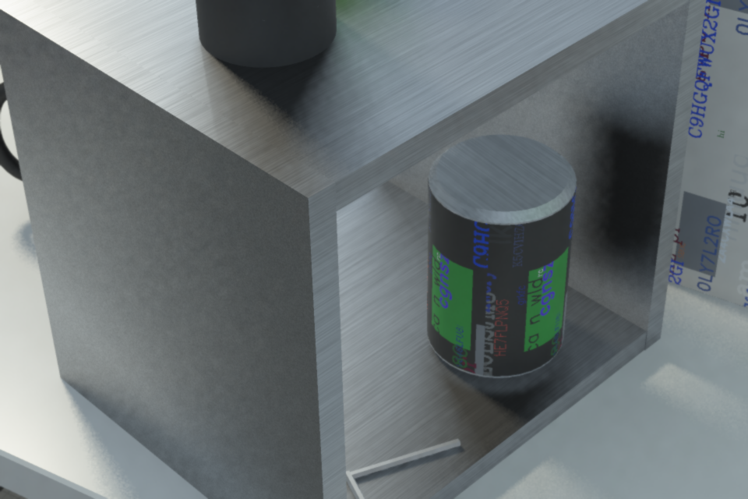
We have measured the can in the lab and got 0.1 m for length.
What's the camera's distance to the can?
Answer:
0.601 m
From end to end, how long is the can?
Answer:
0.1 m
